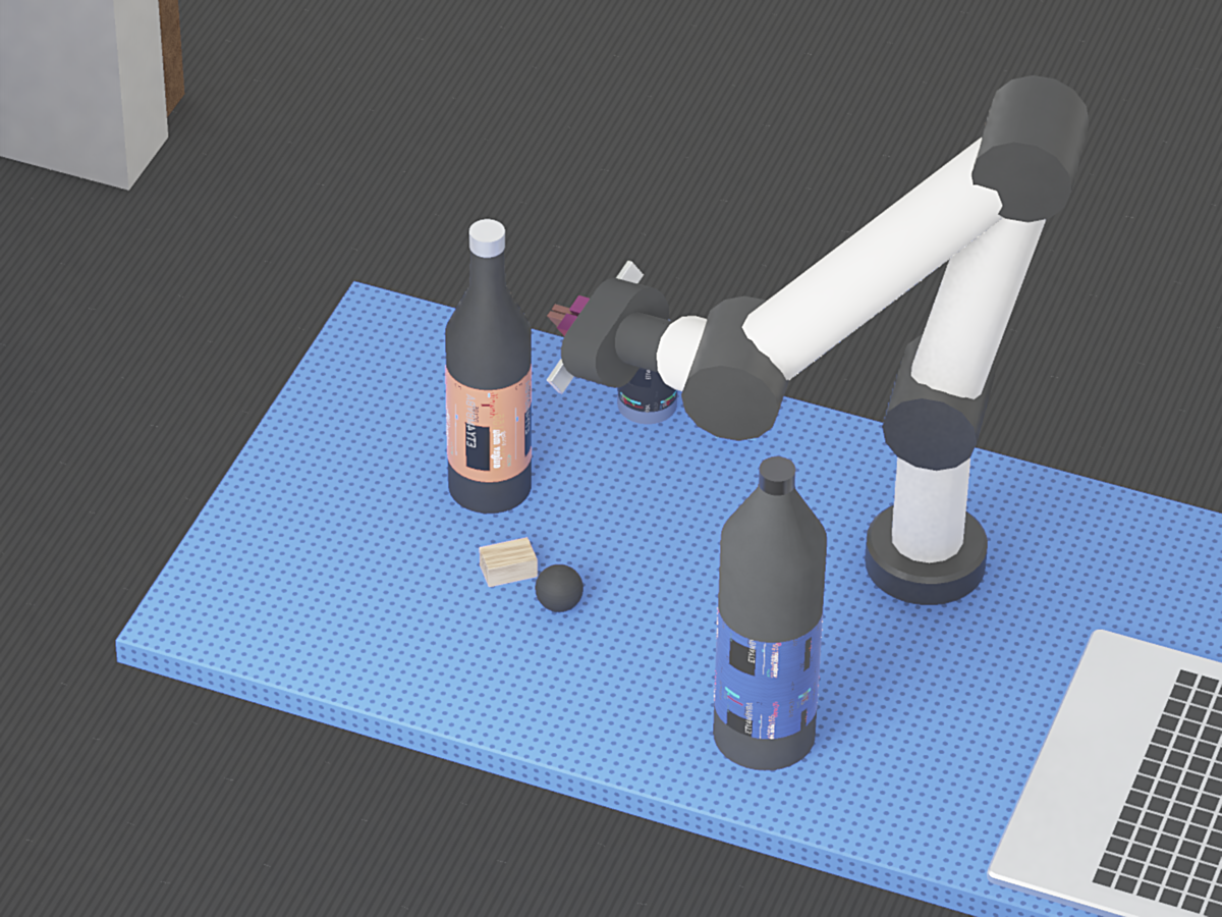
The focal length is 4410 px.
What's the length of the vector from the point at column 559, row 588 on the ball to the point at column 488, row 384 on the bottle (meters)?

0.19

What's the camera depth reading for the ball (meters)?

3.85

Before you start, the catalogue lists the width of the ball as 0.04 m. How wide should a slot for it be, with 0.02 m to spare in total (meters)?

0.06

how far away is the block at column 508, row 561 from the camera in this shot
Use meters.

3.72

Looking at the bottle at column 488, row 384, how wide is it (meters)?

0.07

